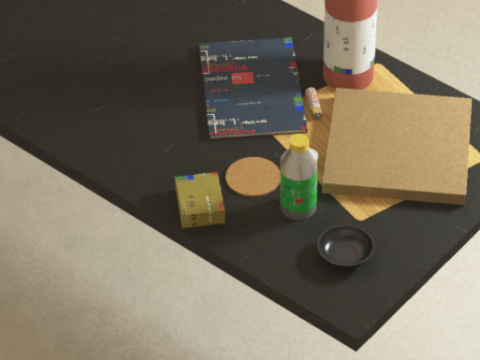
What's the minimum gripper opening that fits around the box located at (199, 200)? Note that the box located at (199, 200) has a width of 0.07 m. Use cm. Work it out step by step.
Actual size = 7.0 cm (from the question)
Answer: 7.0 cm
